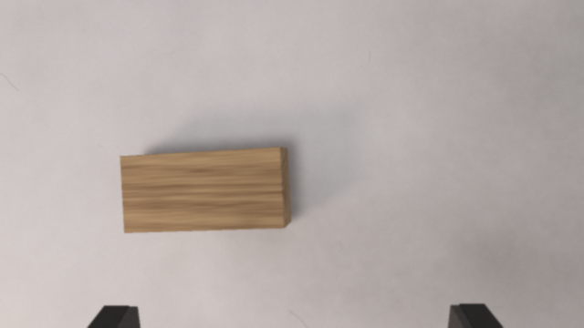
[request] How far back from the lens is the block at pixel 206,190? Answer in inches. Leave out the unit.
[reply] 6
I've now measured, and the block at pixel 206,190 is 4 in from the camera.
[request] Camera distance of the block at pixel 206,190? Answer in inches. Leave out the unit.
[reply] 4
